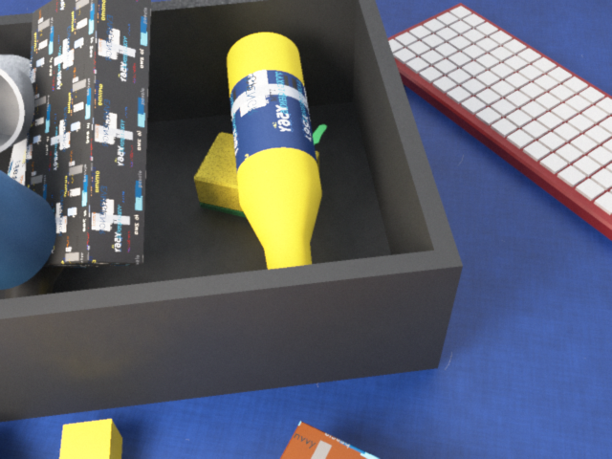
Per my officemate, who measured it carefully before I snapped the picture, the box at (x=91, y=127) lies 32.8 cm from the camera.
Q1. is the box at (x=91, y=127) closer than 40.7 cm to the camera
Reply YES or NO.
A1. YES.

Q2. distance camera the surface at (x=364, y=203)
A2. About 44.3 cm.

